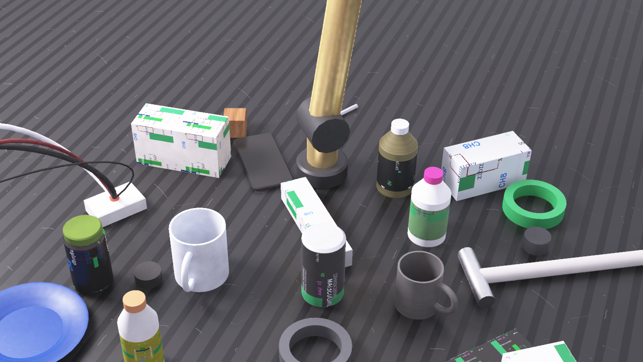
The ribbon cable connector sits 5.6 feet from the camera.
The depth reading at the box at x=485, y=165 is 5.1 feet.
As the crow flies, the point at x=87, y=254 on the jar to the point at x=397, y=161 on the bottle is 1.8 feet.
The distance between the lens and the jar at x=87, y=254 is 4.4 feet.
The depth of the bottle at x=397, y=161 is 5 feet.
